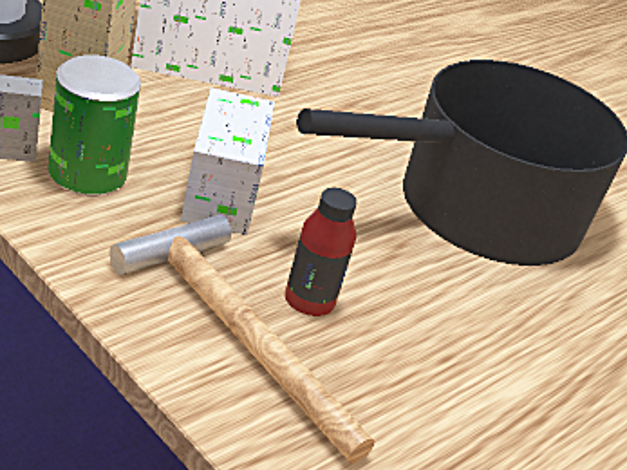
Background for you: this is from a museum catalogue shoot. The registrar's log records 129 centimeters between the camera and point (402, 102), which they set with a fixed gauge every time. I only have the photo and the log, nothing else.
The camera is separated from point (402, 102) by 129 centimeters.
